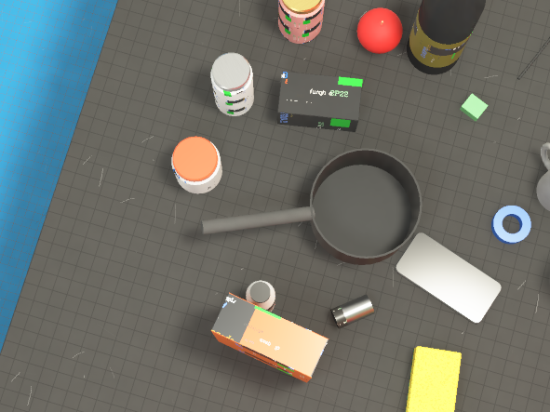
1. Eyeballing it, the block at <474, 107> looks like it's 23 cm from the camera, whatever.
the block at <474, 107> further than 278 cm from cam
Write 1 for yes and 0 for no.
0
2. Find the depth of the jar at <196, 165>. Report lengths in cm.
Roughly 176 cm.
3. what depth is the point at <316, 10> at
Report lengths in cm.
Its depth is about 177 cm.
